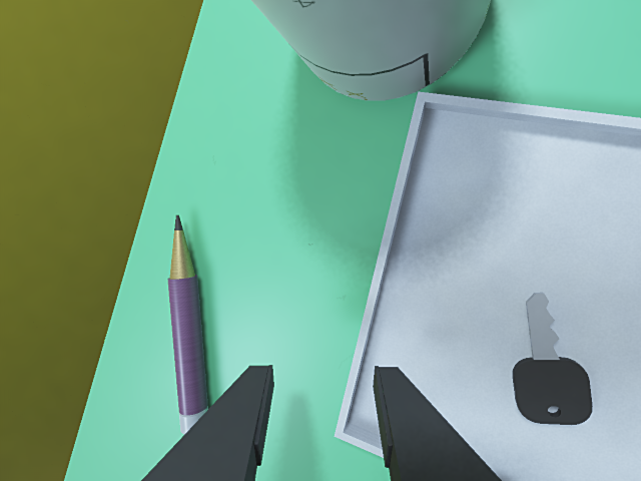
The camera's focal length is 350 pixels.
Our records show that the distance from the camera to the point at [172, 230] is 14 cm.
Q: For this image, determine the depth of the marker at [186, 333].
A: 12.9 cm
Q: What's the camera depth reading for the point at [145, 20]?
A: 37.5 cm
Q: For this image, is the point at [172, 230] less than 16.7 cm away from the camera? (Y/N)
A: Y
